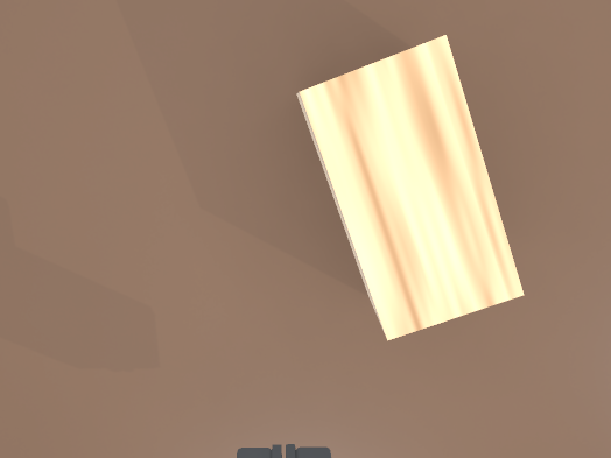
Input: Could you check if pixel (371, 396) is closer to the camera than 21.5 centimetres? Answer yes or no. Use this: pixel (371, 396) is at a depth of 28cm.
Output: No
